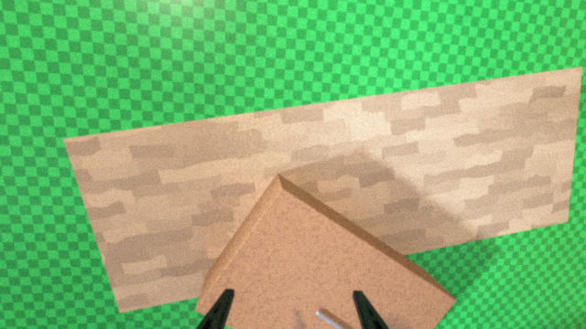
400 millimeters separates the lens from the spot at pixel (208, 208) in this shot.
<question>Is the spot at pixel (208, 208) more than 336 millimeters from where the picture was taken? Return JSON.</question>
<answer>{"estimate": true}</answer>
